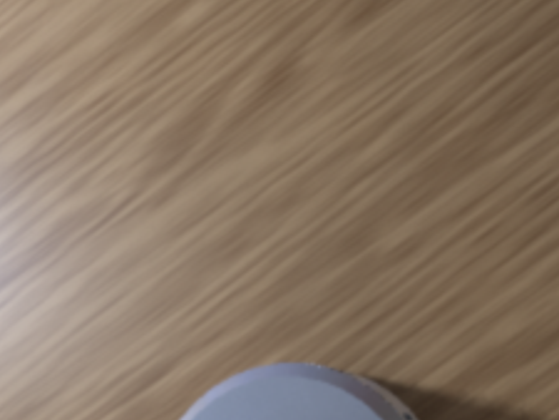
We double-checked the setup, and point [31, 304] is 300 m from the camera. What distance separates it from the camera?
It looks closer to 304 millimetres, so I'd double-check that 300 m.
